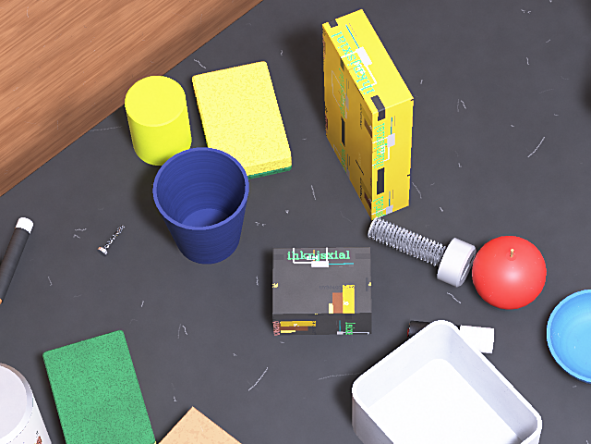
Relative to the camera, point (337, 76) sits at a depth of 5 feet.
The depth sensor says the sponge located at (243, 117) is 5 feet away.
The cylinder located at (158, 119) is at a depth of 5 feet.
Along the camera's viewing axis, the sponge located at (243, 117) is 5 feet out.
